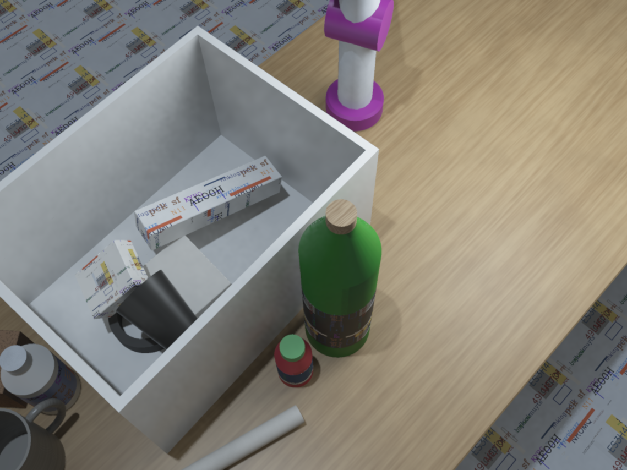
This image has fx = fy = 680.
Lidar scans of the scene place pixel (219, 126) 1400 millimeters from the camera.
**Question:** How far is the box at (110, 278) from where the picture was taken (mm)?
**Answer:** 1135

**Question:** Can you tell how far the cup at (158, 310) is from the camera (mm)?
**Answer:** 1063

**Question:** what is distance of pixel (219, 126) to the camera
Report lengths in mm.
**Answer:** 1400

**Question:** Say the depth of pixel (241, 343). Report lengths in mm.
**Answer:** 1090

